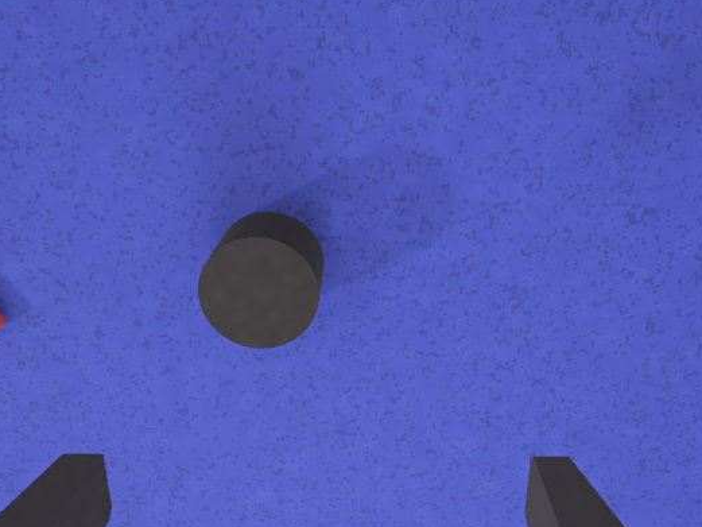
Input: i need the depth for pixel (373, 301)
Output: Roughly 19 cm from the viewpoint.
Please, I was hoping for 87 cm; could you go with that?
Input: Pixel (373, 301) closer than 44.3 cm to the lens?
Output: yes
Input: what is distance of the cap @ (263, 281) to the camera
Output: That's 16.5 cm.
